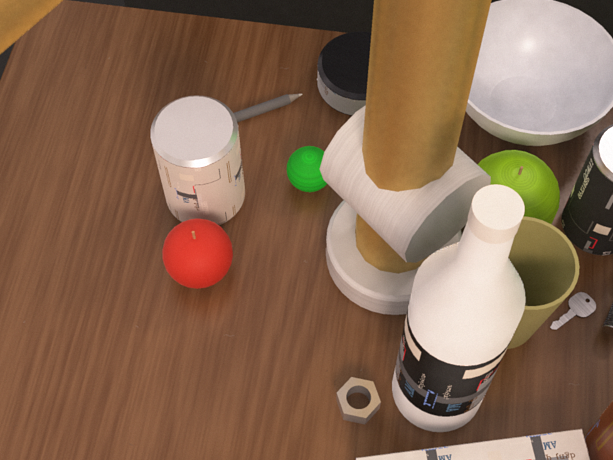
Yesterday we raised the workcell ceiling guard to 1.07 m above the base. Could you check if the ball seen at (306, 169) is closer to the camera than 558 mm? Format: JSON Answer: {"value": false}
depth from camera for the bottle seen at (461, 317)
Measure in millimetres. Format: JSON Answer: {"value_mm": 619}
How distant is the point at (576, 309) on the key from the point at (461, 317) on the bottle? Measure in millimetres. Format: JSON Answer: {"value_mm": 264}
